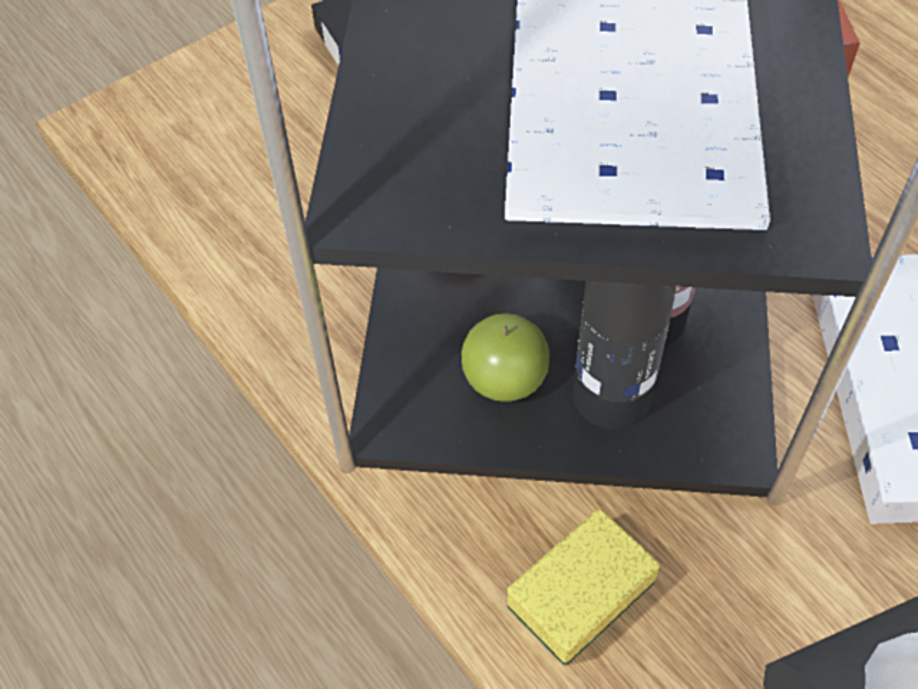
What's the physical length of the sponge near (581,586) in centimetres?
9.5
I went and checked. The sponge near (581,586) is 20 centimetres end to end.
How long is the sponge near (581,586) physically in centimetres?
20
